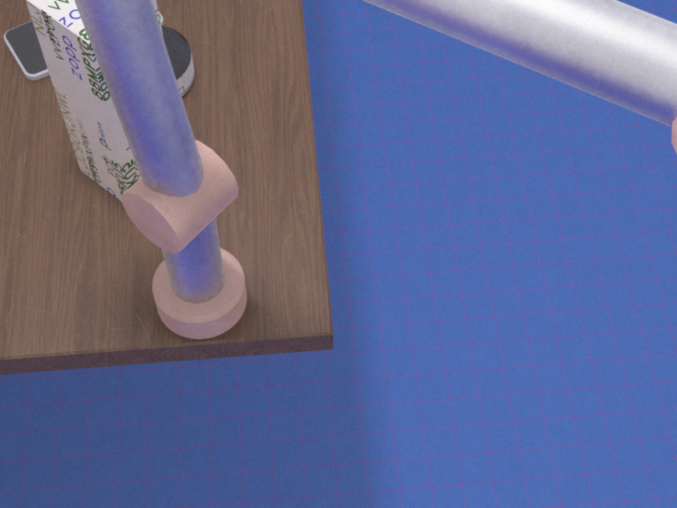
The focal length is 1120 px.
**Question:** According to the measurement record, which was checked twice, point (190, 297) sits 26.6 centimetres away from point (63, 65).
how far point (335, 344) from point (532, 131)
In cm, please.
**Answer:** 67.1 centimetres.

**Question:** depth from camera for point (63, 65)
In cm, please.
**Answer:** 112.3 centimetres.

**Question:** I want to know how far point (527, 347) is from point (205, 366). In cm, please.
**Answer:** 61 centimetres.

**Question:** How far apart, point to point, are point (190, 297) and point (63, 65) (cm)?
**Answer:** 26.6 centimetres.

